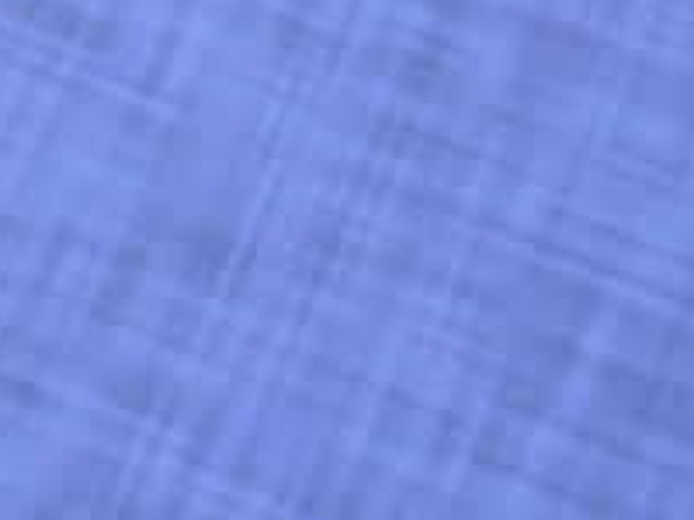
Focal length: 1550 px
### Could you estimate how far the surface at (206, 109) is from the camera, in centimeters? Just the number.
18.1

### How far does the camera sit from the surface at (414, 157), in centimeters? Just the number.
18

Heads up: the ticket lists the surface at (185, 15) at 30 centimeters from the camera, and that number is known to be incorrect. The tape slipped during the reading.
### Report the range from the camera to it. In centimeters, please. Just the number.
18.3

